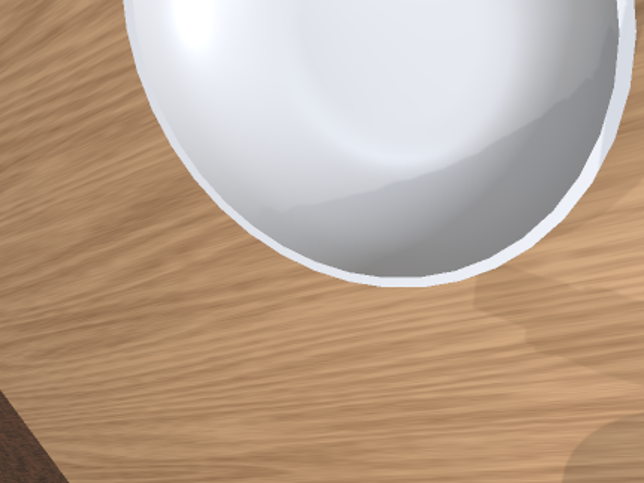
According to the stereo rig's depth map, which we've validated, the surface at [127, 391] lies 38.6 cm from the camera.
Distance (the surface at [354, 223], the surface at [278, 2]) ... 7.8 cm.
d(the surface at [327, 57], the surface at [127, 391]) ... 24.6 cm.
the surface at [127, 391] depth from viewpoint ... 38.6 cm.
